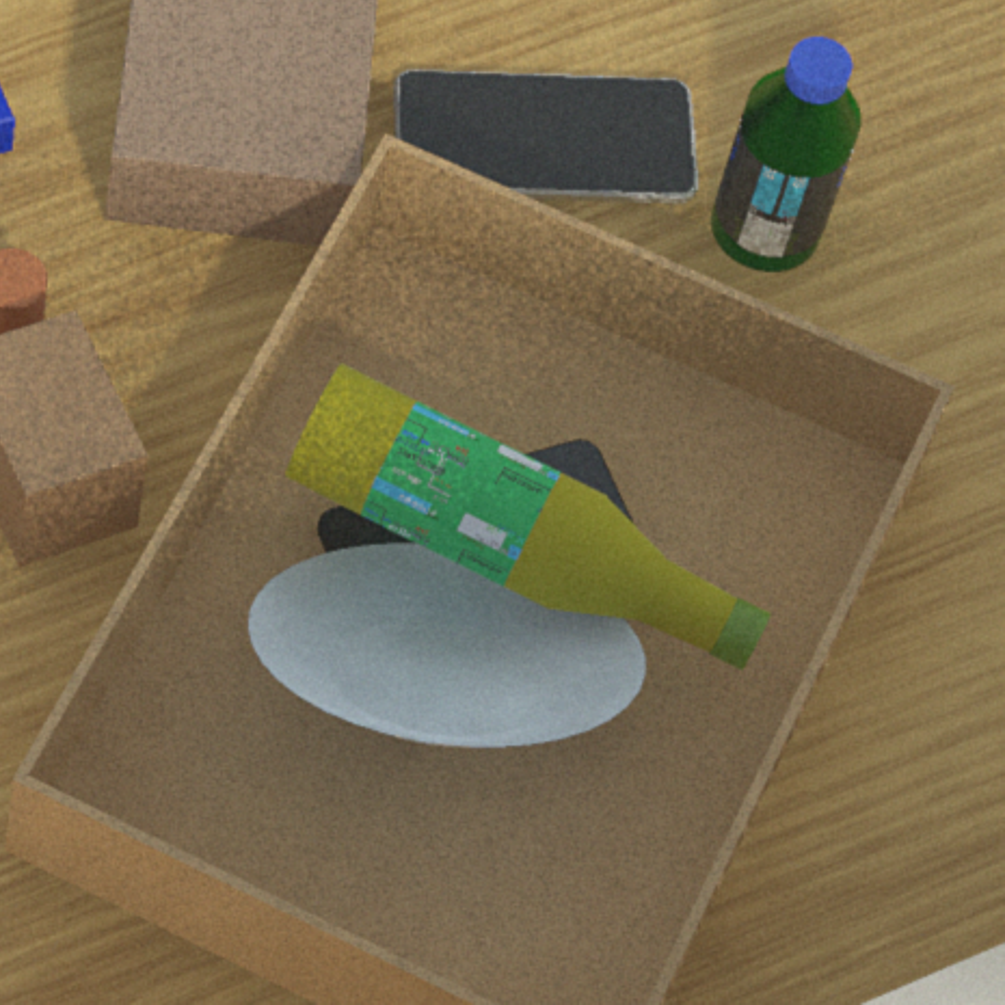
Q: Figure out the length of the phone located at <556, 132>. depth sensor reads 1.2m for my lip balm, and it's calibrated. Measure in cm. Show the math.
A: Distance from the camera ≈ 233.7 cm
Opposite edges: (397, 131), (695, 142)
Apparent size = √((695 − 397)² + (142 − 131)²) = 298 px
Focal length ≈ 4590 px
Real size = distance from the camera × apparent size / focal length = 233.7 × 298 / 4590 = 15.2 cm
